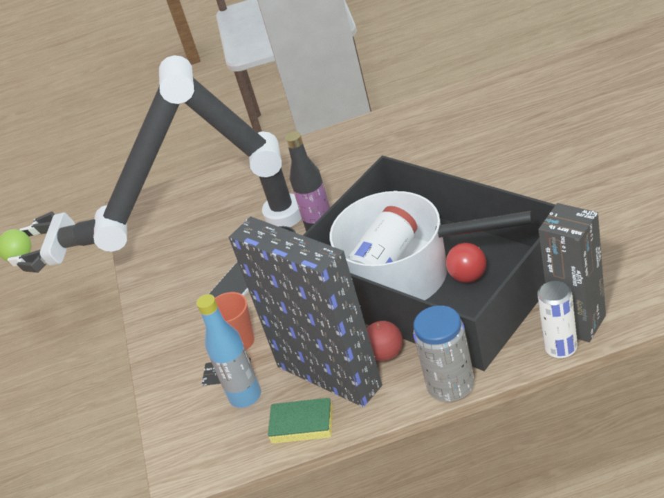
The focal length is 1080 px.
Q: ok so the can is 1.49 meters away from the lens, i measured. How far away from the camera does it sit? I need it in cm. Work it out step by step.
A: Depth ≈ 149.0 cm (given)
Answer: 149.0 cm
